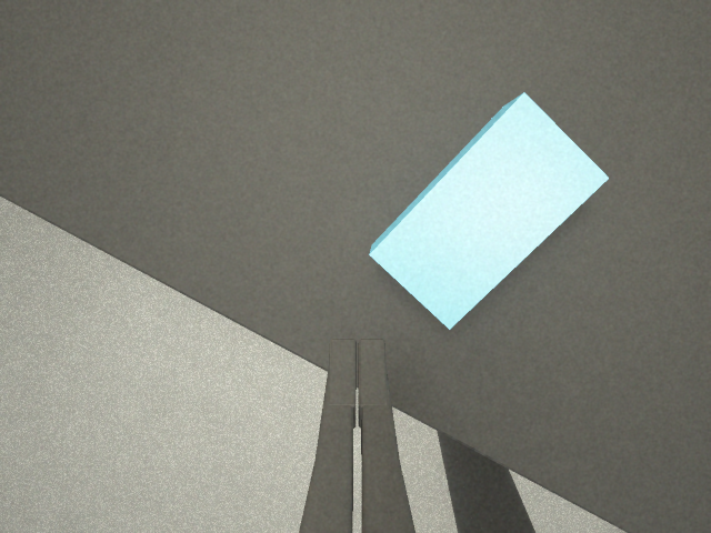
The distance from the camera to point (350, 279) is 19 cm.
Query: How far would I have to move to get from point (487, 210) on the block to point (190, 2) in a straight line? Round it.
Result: 15 cm.
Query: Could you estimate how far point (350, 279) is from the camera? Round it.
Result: 19 cm.
